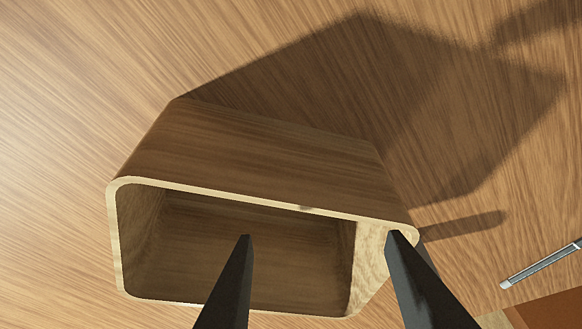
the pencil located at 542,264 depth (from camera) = 30.6 cm
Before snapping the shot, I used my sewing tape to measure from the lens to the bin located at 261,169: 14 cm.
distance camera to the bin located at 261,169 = 14 cm
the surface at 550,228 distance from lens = 26.9 cm
